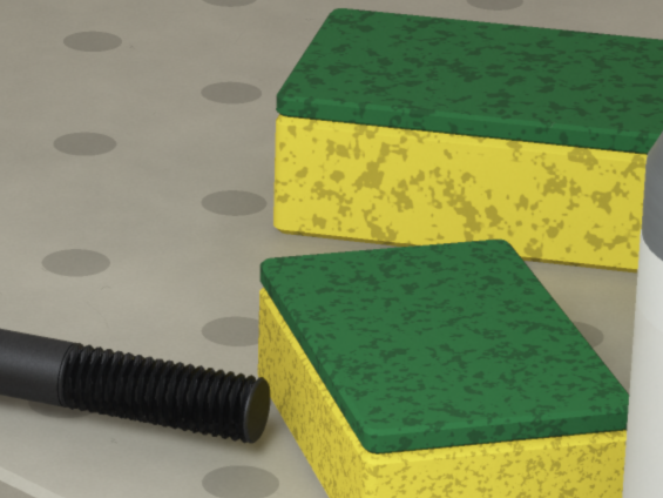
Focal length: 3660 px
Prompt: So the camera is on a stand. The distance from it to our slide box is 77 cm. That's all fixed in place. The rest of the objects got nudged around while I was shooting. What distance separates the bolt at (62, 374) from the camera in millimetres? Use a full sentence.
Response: The range from the camera to the bolt at (62, 374) is 854 mm.

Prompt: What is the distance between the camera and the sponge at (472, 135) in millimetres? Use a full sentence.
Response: The z-distance from the camera to the sponge at (472, 135) is 950 mm.

